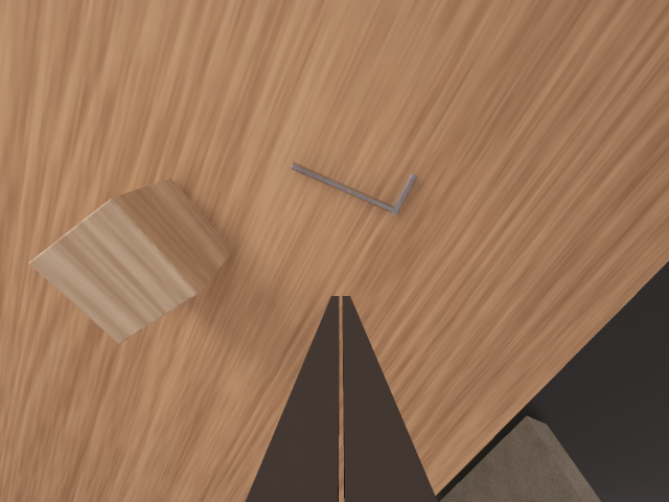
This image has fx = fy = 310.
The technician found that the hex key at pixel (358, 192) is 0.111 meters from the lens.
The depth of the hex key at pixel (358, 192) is 0.111 meters.
